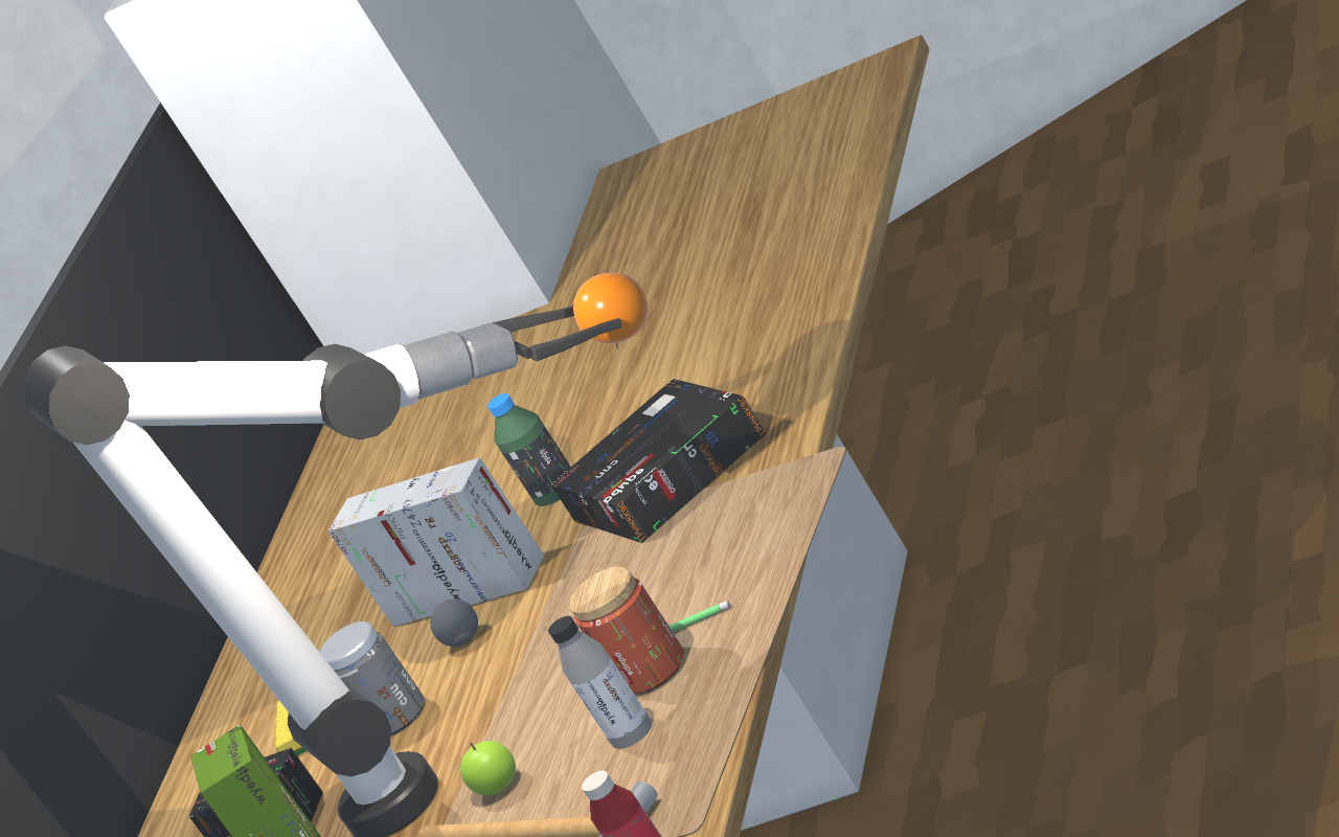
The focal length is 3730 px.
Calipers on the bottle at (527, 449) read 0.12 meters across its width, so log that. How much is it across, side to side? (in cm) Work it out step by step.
True size = 12.0 cm (given)
Answer: 12.0 cm
